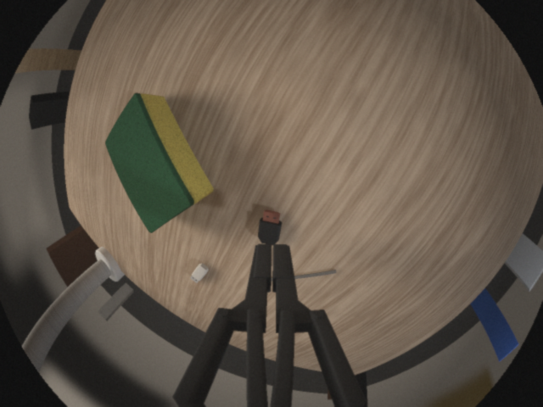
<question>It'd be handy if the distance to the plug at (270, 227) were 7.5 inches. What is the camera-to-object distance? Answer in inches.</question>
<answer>6.1</answer>
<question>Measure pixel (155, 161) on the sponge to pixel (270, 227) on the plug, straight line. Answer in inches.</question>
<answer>4.4</answer>
